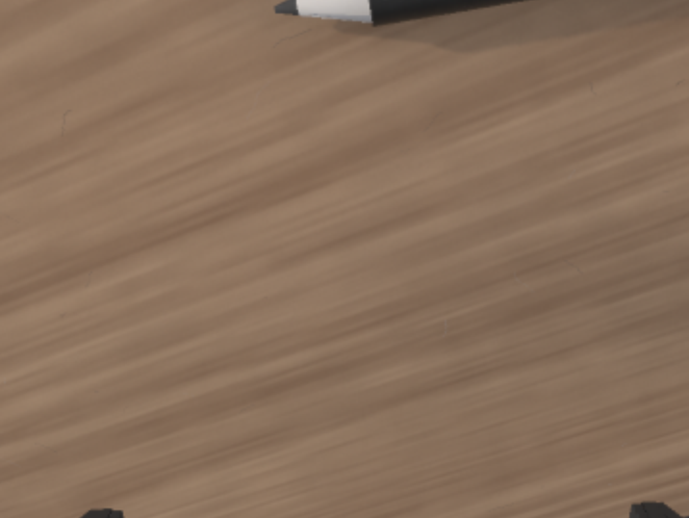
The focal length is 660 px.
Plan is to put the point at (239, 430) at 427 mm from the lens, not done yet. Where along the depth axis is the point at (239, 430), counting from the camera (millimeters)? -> Roughly 254 mm.
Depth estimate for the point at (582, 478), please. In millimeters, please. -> Roughly 267 mm.
